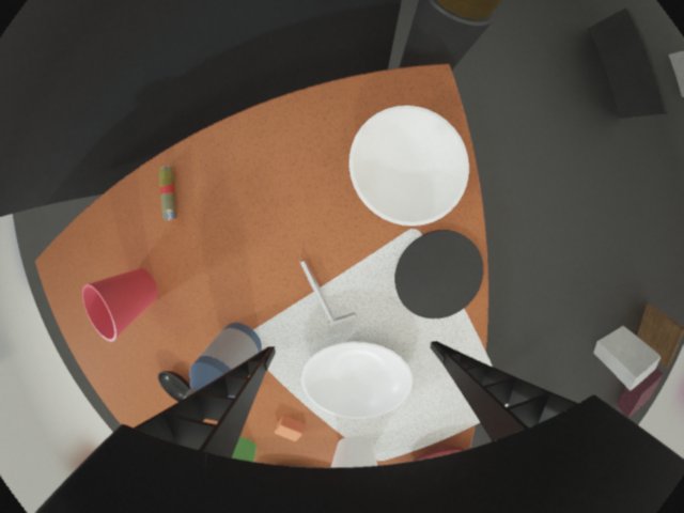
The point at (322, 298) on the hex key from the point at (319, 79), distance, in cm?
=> 53.5 cm
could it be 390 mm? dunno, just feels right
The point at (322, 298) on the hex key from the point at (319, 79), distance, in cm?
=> 53.5 cm
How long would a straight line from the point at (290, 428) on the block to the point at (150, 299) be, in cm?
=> 28.9 cm
